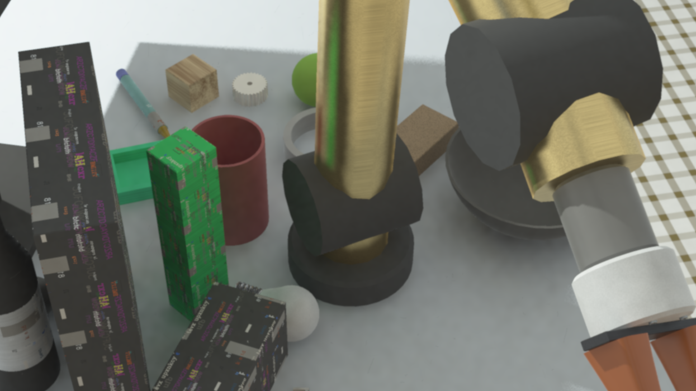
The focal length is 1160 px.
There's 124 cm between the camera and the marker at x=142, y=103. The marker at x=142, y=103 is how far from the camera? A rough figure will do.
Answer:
The camera is 124 cm from the marker at x=142, y=103.
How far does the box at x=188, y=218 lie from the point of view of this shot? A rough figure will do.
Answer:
95 cm.
